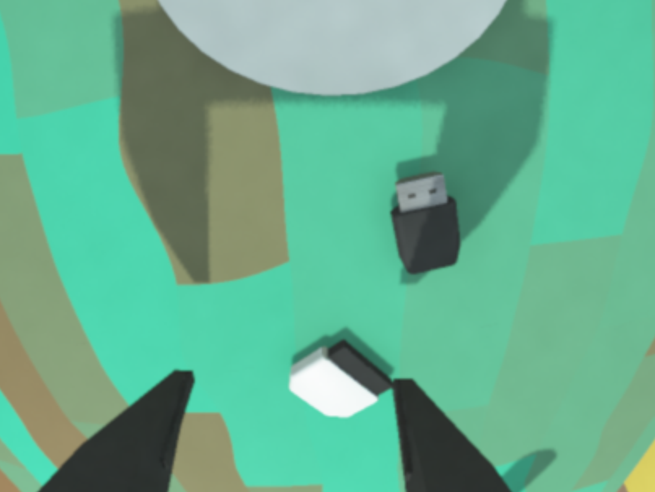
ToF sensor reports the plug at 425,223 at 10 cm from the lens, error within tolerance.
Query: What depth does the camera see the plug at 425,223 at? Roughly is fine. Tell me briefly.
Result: It's 10 cm.
